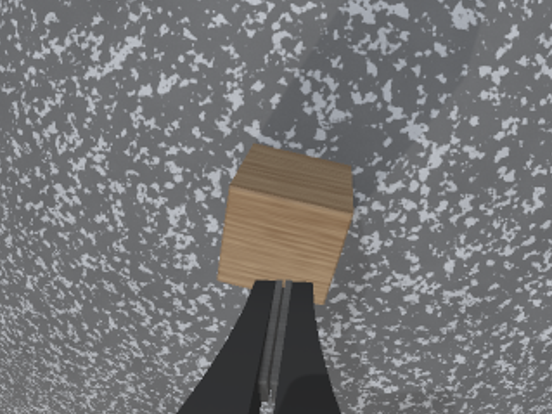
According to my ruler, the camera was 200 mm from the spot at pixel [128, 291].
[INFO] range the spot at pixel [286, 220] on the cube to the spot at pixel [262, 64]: 56 mm.
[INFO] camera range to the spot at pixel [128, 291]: 200 mm.
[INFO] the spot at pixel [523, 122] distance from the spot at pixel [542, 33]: 34 mm.
